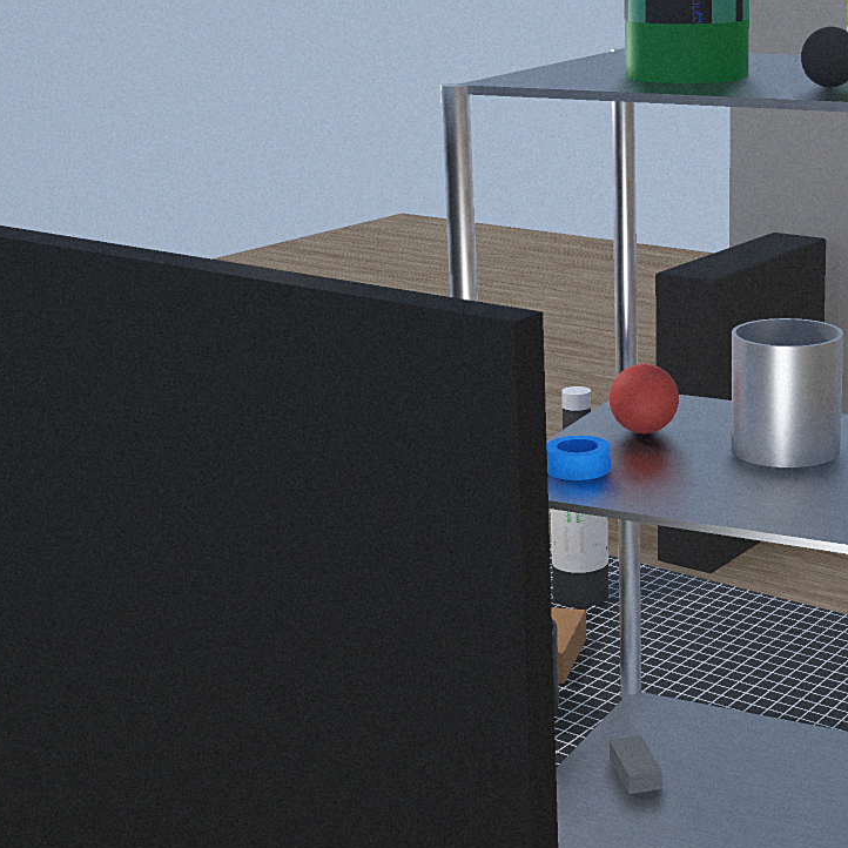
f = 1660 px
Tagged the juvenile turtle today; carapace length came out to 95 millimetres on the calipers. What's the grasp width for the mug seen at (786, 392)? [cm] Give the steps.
Depth ≈ 127.3 cm
Edges: (732, 392), (841, 392)
Size in pixels = 841 - 732 = 109 px
Real size = depth × size in pixels / focal length = 127.3 × 109 / 1660 = 8.4 cm
